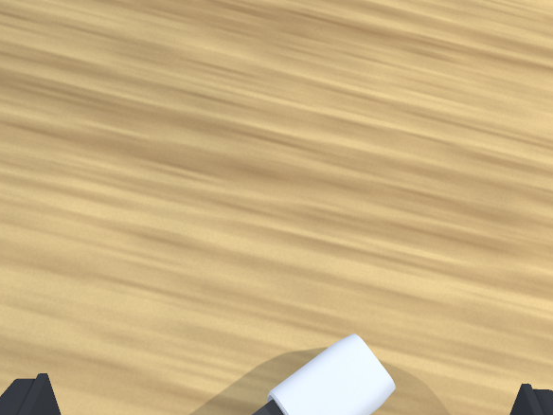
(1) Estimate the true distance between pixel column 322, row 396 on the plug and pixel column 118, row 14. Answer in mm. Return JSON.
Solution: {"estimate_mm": 160}
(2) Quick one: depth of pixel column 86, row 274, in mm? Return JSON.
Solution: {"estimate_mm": 168}
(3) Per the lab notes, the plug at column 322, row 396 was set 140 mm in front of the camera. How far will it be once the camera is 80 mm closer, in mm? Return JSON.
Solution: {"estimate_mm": 60}
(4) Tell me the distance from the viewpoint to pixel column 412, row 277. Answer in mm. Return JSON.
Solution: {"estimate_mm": 177}
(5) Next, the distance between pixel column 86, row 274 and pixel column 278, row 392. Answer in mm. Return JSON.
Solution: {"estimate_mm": 70}
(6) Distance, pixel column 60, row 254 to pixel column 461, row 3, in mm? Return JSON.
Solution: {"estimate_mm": 189}
